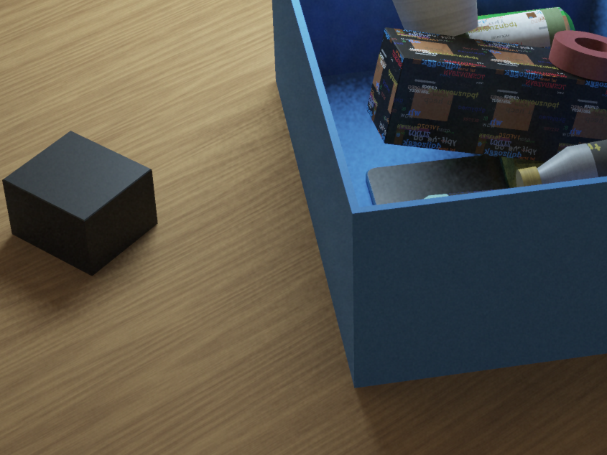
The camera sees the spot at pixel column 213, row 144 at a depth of 1.52 m.
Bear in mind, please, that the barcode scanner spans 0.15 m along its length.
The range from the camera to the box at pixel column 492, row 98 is 1.34 m.
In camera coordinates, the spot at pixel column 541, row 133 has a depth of 1.37 m.
